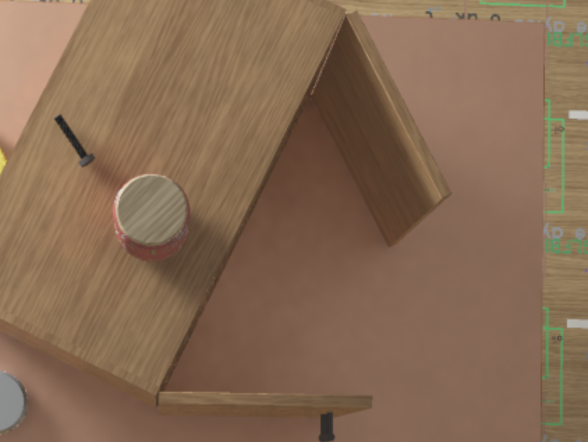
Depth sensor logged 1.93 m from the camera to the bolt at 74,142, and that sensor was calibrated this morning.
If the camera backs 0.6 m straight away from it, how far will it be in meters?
2.53 m
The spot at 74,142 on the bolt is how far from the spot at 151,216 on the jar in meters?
0.17 m
